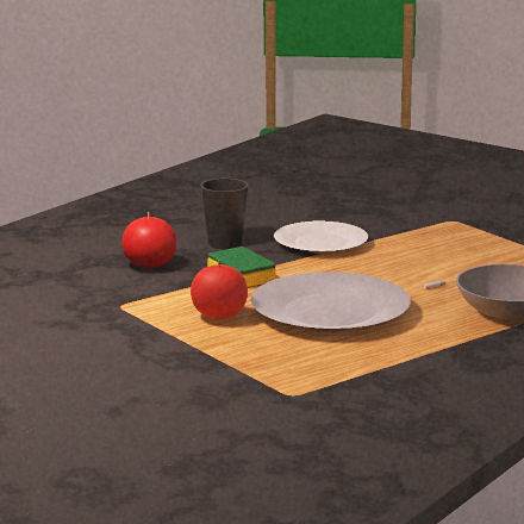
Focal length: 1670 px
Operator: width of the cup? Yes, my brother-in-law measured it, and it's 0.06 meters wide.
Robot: 0.06 meters
